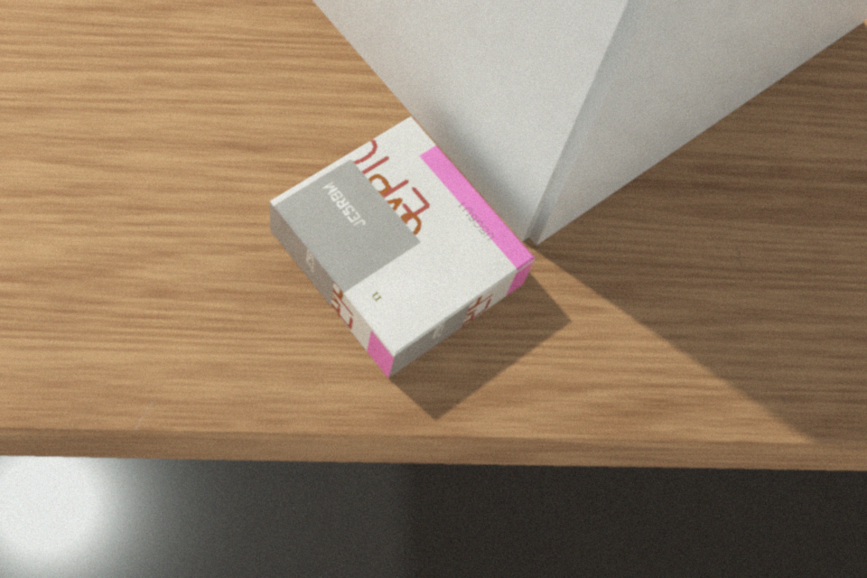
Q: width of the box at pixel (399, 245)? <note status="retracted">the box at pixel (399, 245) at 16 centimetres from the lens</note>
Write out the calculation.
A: Distance: about 41.3 cm
Edge pixels: (325, 299), (470, 184)
Size in the image = sqrt((470 - 325)^2 + (299 - 184)^2) = 185 px
Focal length: about 1130 px
Physical size = distance * size in the image / focal length = 41.3 * 185 / 1130 = 6.8 cm
